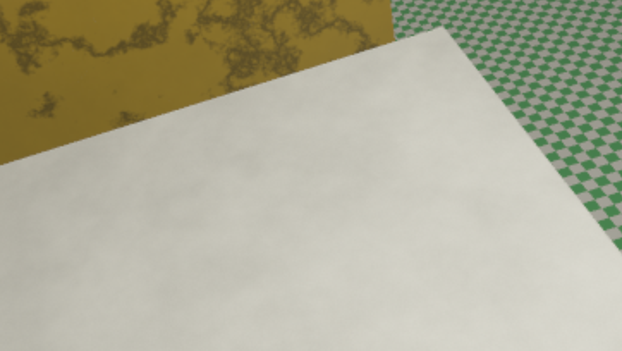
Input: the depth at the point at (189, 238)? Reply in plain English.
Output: It's 0.391 meters away.
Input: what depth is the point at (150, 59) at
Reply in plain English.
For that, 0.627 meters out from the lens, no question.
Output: The answer is 0.627 meters.
